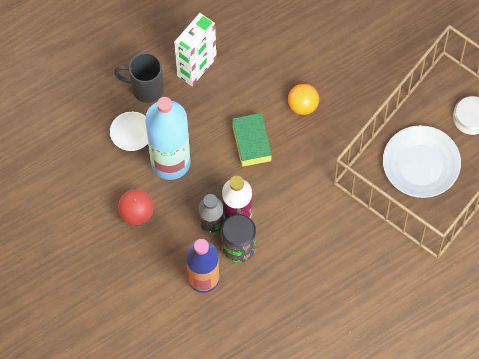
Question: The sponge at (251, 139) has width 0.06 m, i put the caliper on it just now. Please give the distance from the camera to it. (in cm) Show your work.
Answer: Real span ≈ 6.0 cm, as given
Opposite edges: (236, 143), (267, 136)
Apparent span = √((267 − 236)² + (143 − 136)²) = 32 px
Focal length ≈ 1860 px
Distance = focal length × real span ÷ apparent span = 1860 × 6.0 ÷ 32 = 348.8 cm
